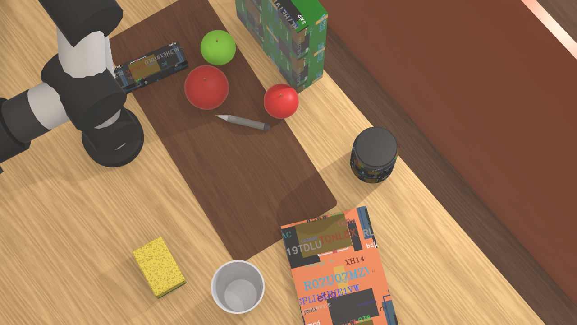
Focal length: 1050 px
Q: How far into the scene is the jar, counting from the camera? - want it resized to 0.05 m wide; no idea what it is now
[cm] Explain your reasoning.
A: Physical span ≈ 7.6 cm
Opposite edges: (352, 147), (395, 162)
Span in pixels = √((395 − 352)² + (162 − 147)²) = 46 px
Distance = focal length × physical span ÷ span in pixels = 1050 × 7.6 ÷ 46 = 173.5 cm
